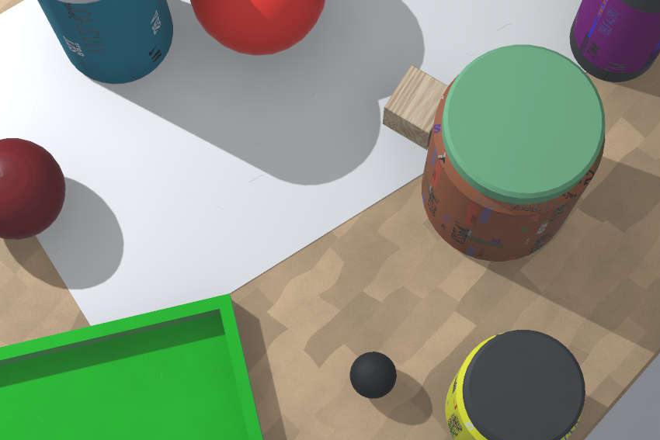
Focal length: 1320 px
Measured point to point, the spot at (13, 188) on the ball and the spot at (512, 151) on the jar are 26.8 cm apart.
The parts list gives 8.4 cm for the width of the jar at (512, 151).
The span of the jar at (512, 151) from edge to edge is 8.4 cm.
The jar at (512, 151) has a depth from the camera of 64.1 cm.
